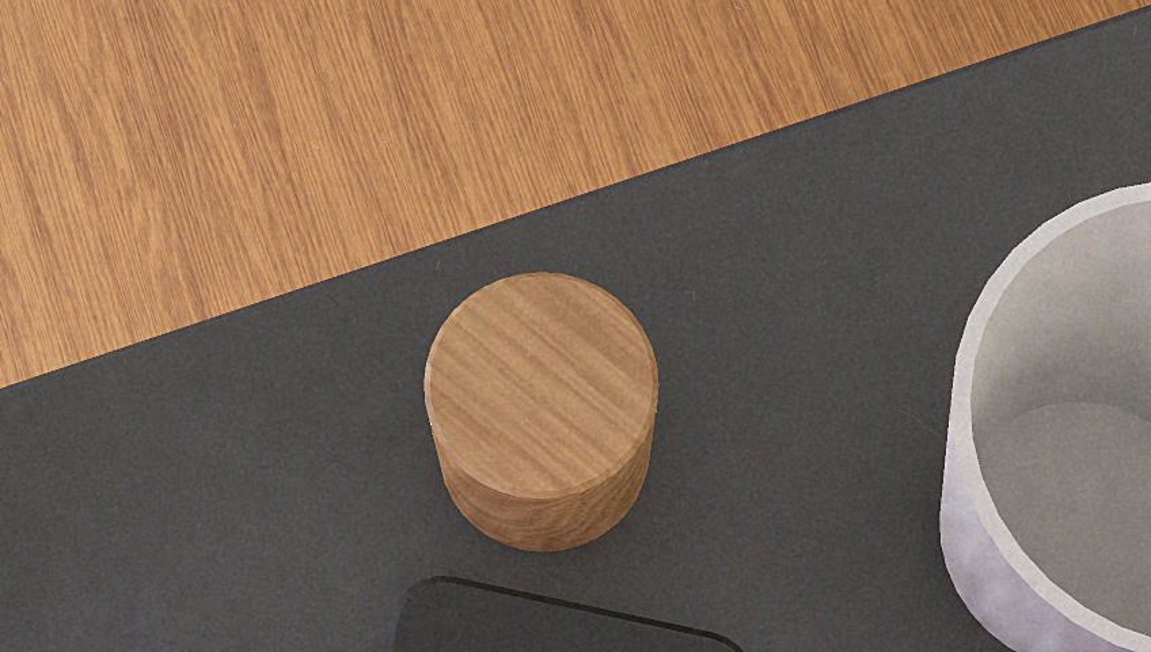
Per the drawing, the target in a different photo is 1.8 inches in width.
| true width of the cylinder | 1.6 inches |
